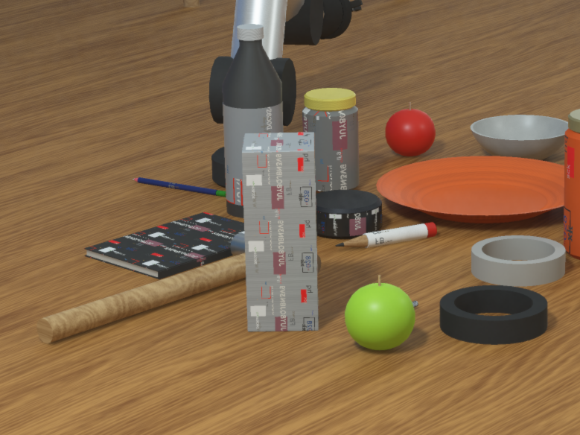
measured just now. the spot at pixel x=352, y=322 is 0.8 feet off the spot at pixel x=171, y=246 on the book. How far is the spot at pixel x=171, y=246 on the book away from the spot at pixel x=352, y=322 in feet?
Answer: 0.8 feet
